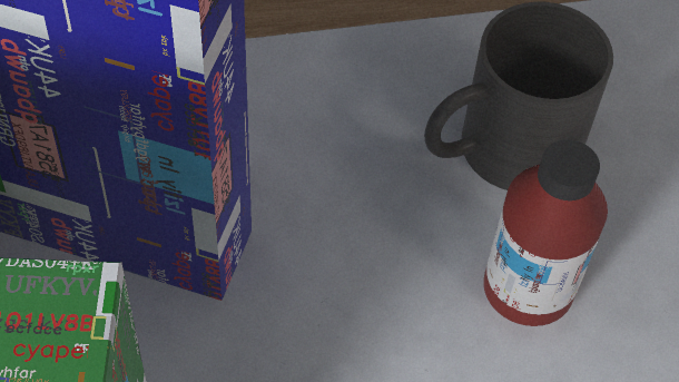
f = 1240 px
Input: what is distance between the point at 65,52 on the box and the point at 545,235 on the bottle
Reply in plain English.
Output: It's about 26.9 centimetres.
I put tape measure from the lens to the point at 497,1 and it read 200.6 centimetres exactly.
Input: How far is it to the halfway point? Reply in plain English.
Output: Going by the figure you gave, it's 100.3 centimetres.
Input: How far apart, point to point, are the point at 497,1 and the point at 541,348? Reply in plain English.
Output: Straight line: 133.5 centimetres.
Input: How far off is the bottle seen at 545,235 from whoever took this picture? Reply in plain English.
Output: The camera is 66.9 centimetres from the bottle seen at 545,235.
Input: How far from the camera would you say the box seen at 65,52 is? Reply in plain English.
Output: 58.8 centimetres from the camera.
